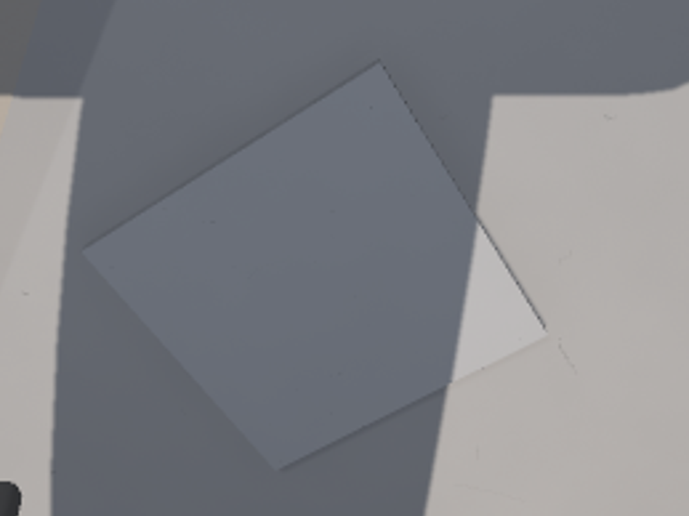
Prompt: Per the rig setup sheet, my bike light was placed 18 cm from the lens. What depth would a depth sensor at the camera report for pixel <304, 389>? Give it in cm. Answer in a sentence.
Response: The camera is 25.2 cm from pixel <304, 389>.

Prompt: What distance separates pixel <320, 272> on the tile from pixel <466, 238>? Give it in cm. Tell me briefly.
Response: Around 4 cm, point to point.

